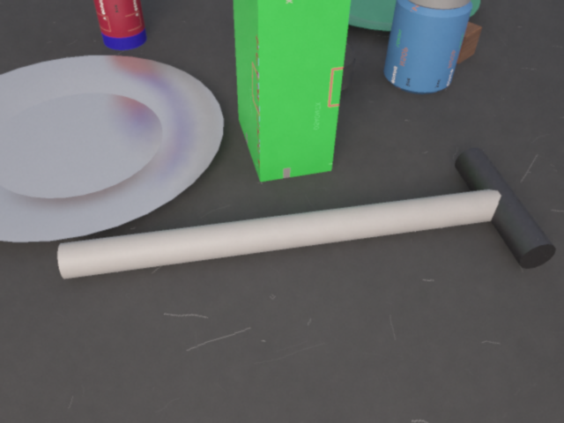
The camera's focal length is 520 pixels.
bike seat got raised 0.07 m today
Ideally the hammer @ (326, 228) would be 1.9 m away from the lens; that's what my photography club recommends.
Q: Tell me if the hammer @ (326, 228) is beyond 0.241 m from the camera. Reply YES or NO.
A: YES
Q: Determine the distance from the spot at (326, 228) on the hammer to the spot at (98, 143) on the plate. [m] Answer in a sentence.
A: They're about 0.23 m apart.
